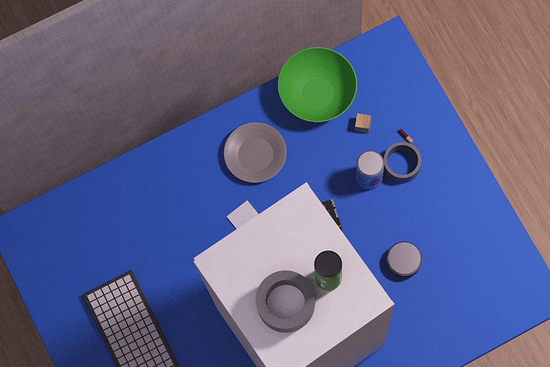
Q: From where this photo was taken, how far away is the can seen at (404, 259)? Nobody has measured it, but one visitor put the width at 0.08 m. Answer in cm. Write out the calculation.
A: Actual size ~ 8.5 cm
Edges: (386, 259), (421, 259)
Size in pixels = 421 - 386 = 35 px
Focal length ~ 1290 px
Distance from the camera = focal length * actual size / size in pixels = 1290 * 8.5 / 35 = 313.3 cm
